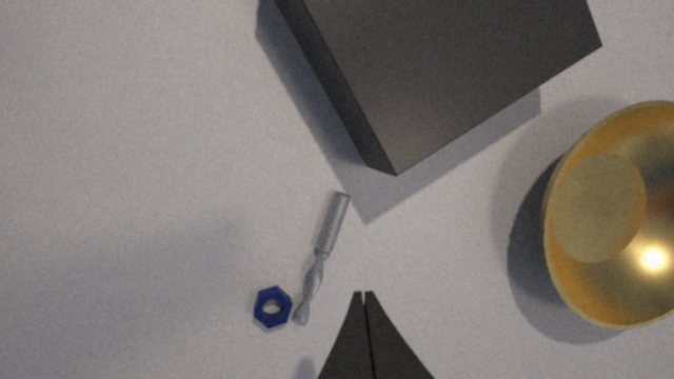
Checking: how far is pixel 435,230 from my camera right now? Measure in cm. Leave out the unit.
25.4
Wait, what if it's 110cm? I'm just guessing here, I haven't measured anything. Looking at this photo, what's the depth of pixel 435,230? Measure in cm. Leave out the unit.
25.4
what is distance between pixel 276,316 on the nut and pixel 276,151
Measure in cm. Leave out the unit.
9.4
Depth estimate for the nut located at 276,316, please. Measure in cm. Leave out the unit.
23.4
